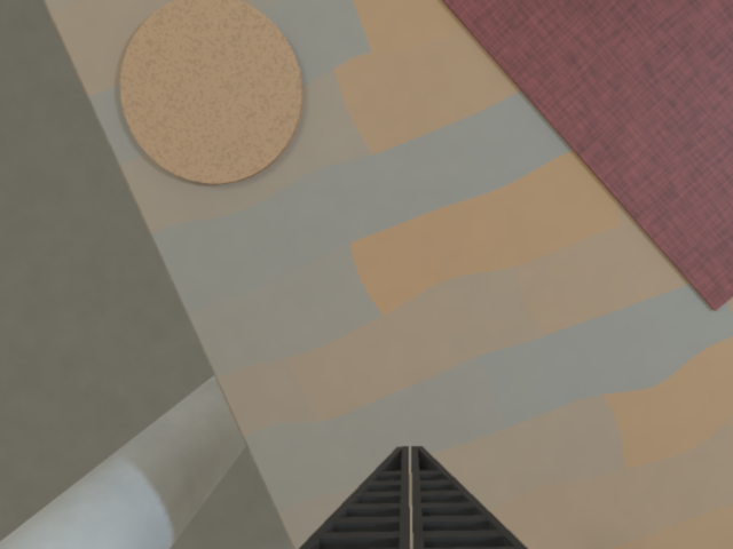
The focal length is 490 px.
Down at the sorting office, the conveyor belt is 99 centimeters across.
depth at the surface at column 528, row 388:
24 centimeters
